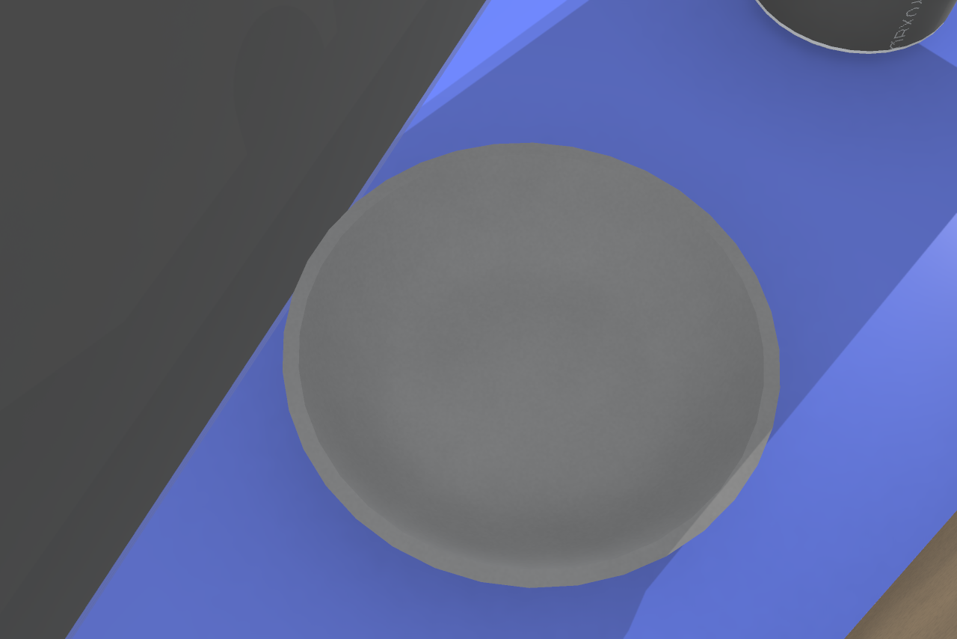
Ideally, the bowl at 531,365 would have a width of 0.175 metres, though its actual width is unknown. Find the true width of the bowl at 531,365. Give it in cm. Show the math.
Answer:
Depth ≈ 20.1 cm
Edges: (282, 365), (779, 365)
Span in pixels = 779 − 282 = 497 px
Focal length ≈ 1080 px
Actual span = depth × span in pixels ÷ focal length = 20.1 × 497 ÷ 1080 = 9.2 cm
